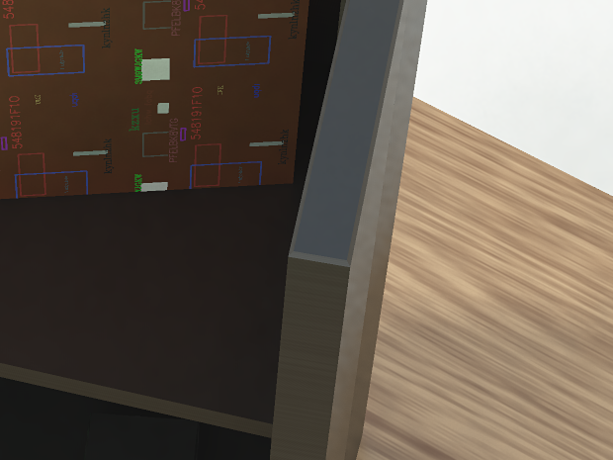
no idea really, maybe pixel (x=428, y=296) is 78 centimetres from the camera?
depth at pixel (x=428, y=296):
108.2 centimetres
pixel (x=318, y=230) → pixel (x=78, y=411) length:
56 centimetres
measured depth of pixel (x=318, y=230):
46.9 centimetres
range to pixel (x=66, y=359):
73.6 centimetres
